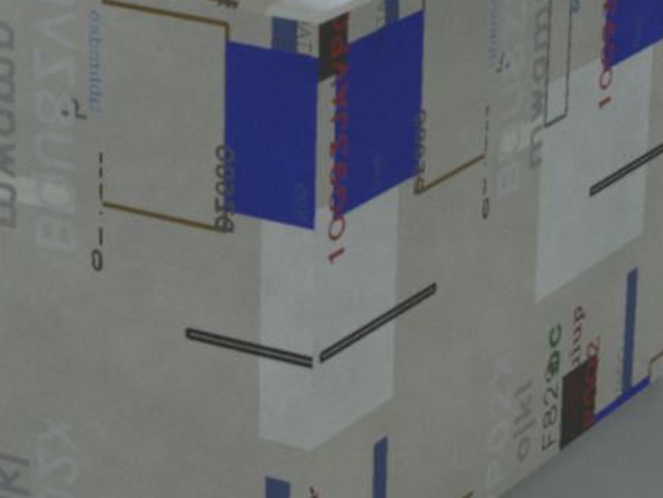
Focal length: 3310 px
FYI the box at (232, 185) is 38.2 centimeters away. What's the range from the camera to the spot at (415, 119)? The depth is 39.4 centimeters.
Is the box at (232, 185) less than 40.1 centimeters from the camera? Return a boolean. true
